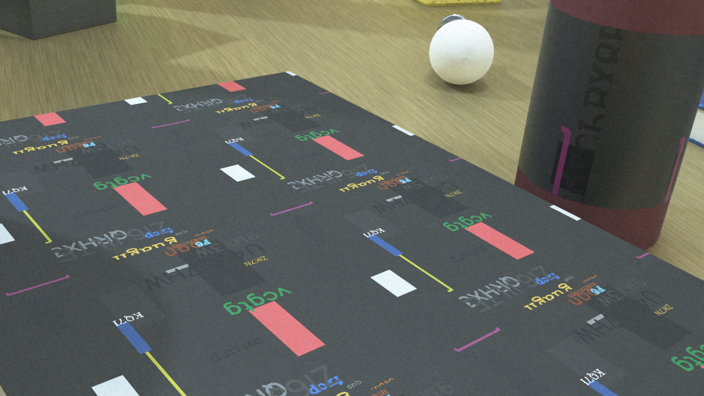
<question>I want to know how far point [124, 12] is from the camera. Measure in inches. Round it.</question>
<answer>16 inches</answer>
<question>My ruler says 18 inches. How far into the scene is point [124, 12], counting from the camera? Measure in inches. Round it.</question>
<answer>18 inches</answer>
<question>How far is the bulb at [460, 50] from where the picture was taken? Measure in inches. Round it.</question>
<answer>14 inches</answer>
